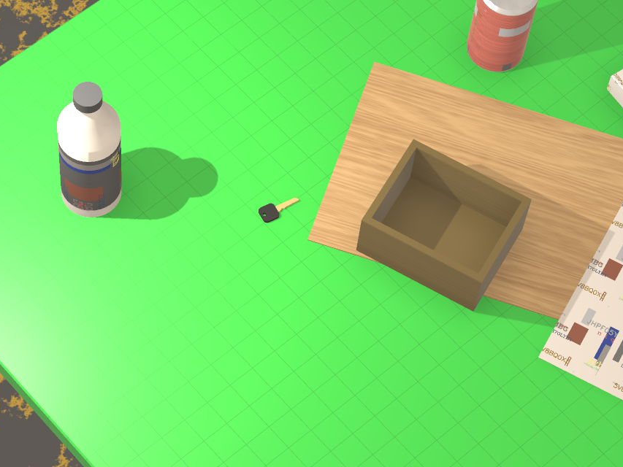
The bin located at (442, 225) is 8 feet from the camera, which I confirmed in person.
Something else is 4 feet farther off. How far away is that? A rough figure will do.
12 feet.
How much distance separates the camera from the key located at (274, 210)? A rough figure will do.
8 feet.
